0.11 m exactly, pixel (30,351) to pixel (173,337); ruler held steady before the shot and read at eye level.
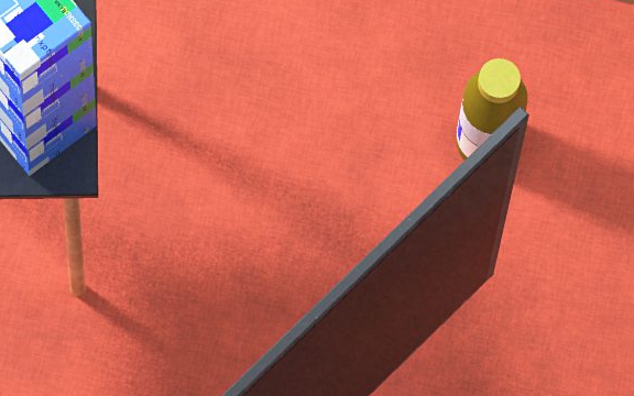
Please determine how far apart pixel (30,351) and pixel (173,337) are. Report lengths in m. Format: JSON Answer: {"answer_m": 0.11}
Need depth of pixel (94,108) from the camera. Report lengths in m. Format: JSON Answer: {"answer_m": 3.43}
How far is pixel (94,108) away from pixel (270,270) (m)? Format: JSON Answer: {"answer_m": 0.38}
